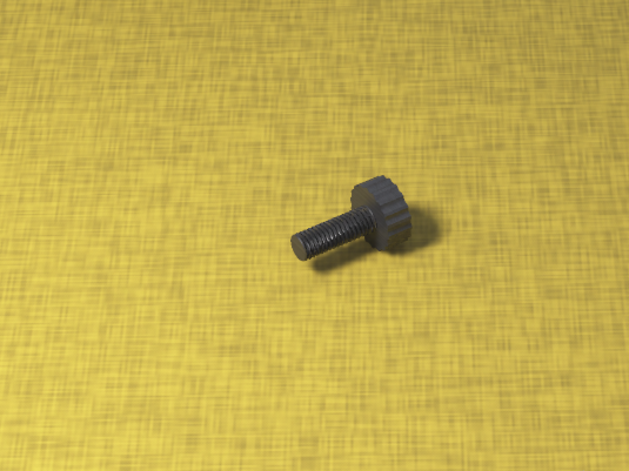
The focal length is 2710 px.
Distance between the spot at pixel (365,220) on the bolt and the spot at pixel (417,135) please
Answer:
71 millimeters
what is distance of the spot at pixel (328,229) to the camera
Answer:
903 millimeters
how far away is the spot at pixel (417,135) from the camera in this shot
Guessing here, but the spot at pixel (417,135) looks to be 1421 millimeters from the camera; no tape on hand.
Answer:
968 millimeters
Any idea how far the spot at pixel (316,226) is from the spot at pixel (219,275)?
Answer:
37 millimeters
